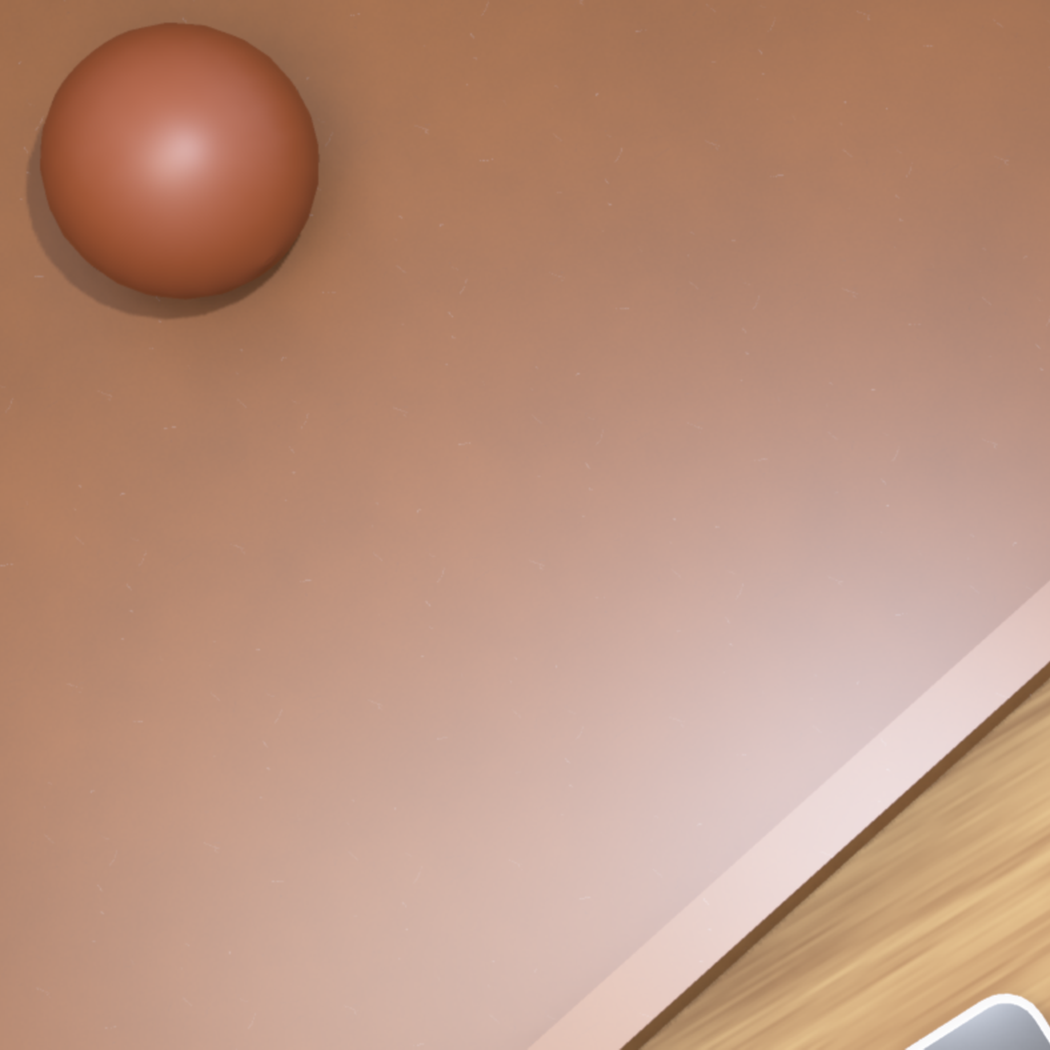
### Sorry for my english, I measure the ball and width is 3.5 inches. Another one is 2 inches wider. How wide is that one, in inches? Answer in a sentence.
That would be 5.5 inches.

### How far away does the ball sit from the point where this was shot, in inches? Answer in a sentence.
The camera is 36.8 inches from the ball.

